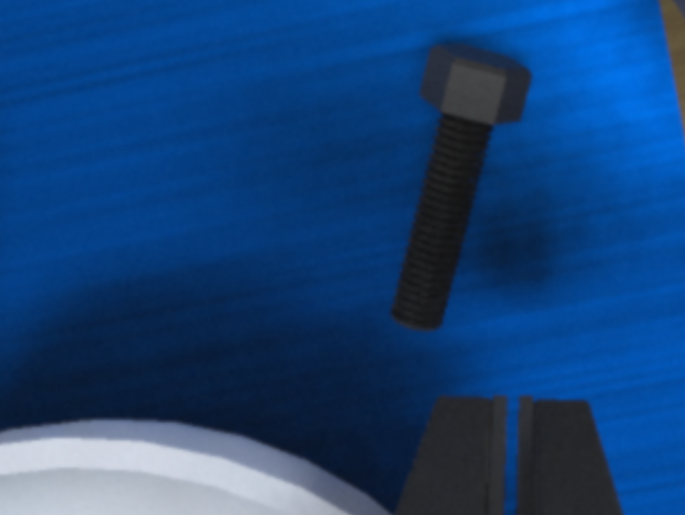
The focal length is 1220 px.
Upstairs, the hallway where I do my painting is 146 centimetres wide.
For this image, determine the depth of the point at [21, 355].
~14.7 centimetres
